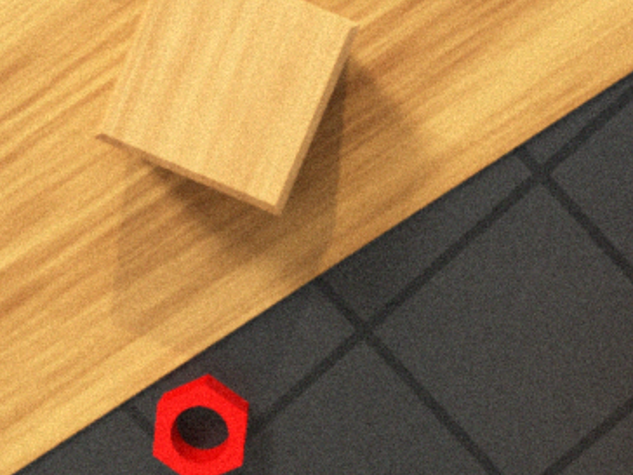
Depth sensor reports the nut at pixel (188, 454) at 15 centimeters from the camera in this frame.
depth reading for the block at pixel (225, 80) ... 12.2 centimeters.
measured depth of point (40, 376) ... 15.2 centimeters.
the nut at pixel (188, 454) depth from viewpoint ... 15 centimeters.
